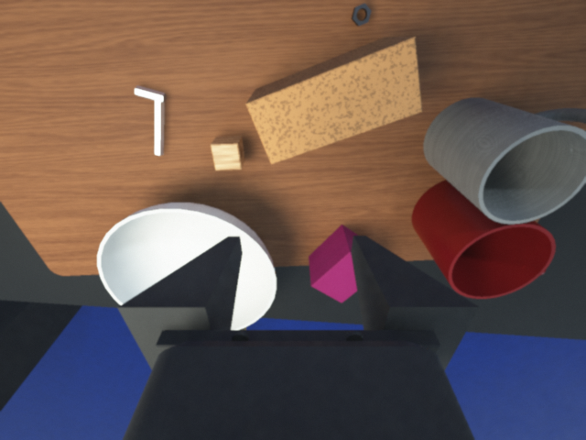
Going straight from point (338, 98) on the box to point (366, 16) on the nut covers 8.4 cm.
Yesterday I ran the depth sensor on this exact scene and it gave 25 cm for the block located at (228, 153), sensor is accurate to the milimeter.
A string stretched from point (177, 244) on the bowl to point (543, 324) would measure 55.3 cm.
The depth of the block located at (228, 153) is 25 cm.
